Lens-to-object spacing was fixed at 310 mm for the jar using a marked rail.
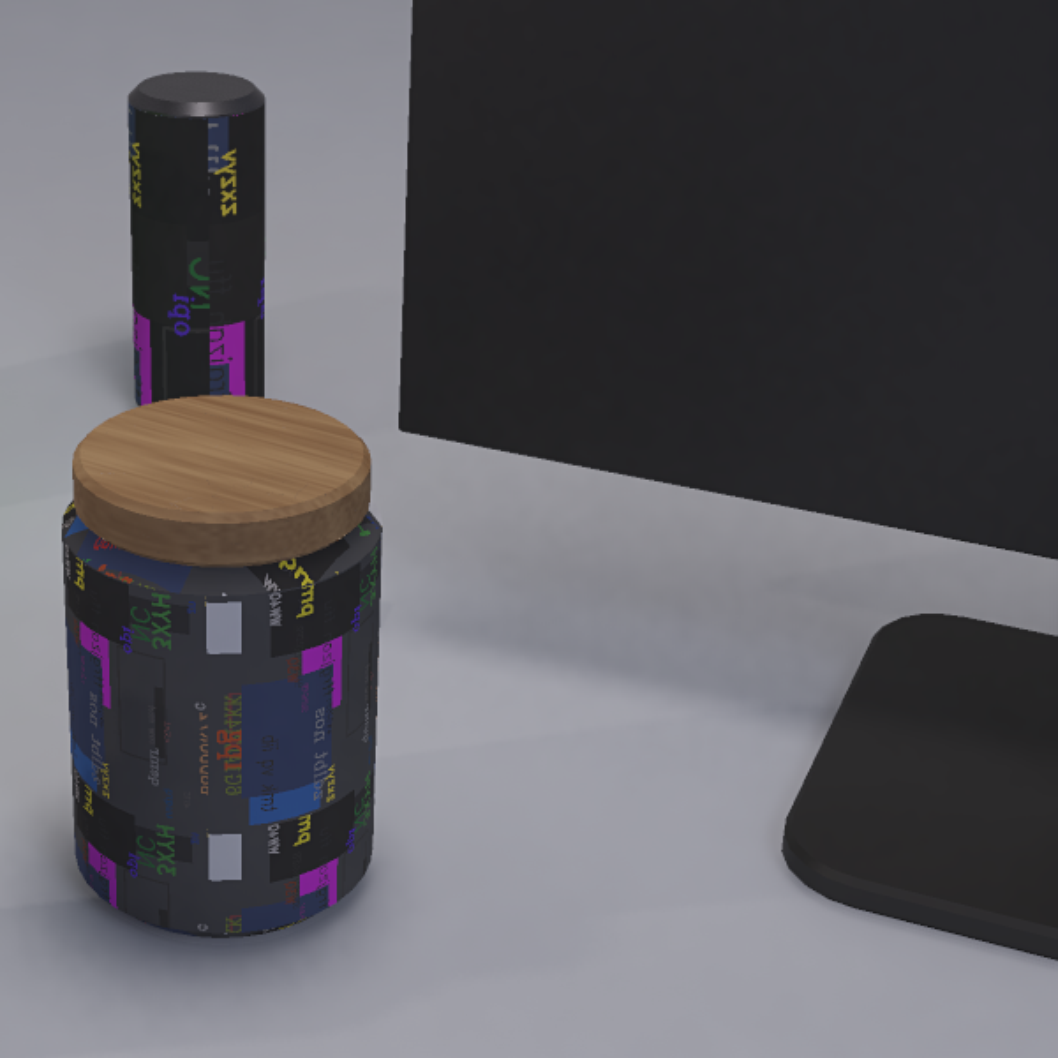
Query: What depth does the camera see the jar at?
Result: The distance from the camera to the jar is 310 mm.
